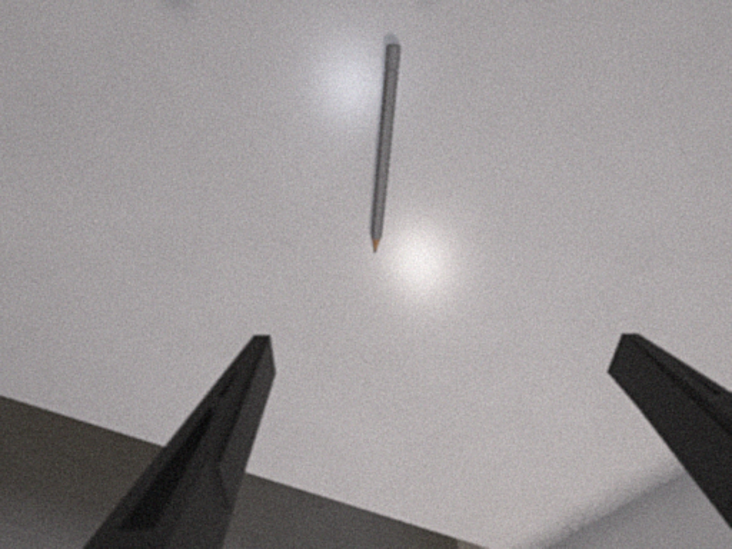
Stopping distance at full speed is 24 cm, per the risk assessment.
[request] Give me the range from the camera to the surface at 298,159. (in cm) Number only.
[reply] 23.6
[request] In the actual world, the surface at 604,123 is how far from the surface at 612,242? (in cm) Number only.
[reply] 9.4
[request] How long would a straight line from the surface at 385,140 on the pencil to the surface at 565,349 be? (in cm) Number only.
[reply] 25.8
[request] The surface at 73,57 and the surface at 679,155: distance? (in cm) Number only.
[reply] 38.5
